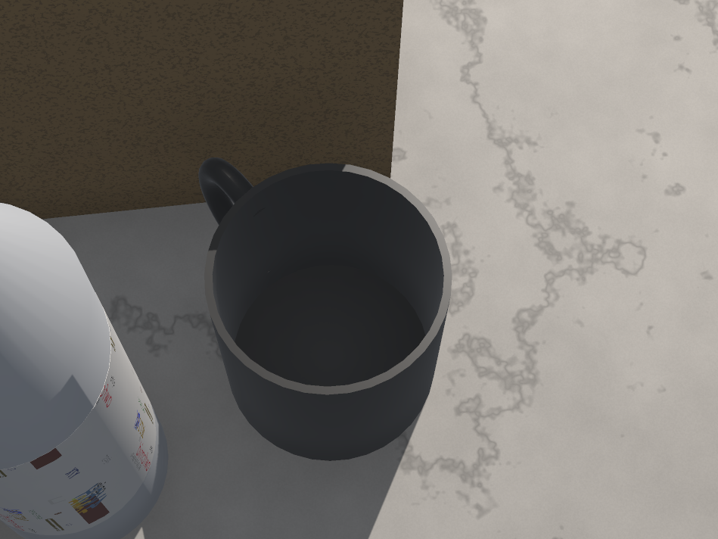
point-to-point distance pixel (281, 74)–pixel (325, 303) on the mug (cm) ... 12
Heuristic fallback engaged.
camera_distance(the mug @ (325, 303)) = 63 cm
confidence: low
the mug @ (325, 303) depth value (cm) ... 59.2
